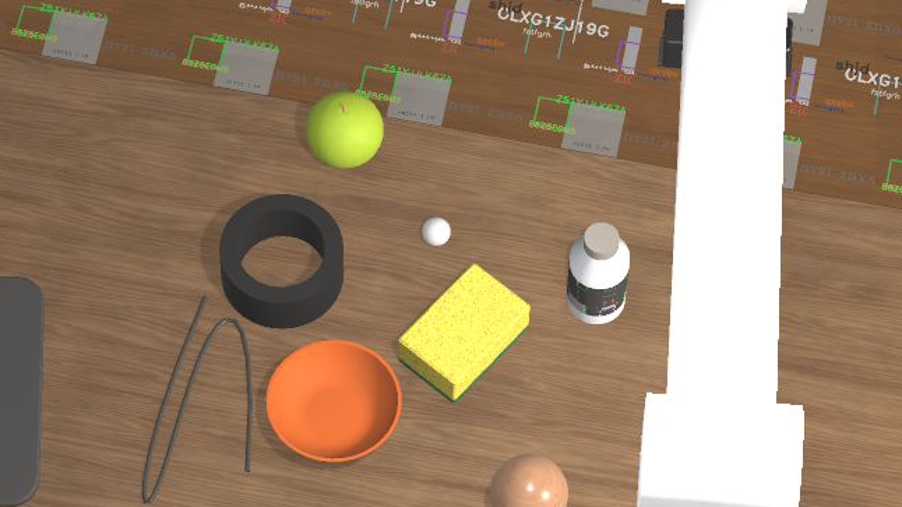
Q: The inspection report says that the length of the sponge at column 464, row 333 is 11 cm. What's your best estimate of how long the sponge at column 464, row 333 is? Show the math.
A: Actual size ≈ 11.0 cm (your figure)
There's nothing to calculate: the length is 11.0 cm.
